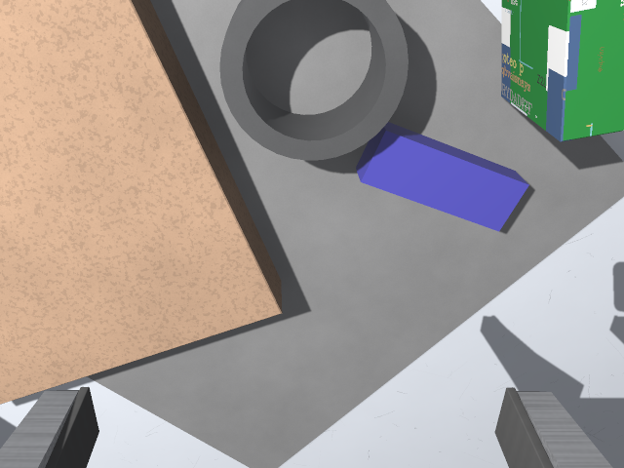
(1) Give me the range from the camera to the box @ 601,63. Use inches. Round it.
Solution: Estimated at 11 inches.
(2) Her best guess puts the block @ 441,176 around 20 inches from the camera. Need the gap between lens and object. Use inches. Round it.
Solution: Approximately 14 inches.
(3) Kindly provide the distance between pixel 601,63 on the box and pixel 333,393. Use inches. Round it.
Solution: I get 13 inches.
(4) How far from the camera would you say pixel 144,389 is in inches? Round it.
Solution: Around 18 inches.
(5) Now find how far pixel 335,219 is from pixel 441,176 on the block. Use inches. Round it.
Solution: Looks like 3 inches.
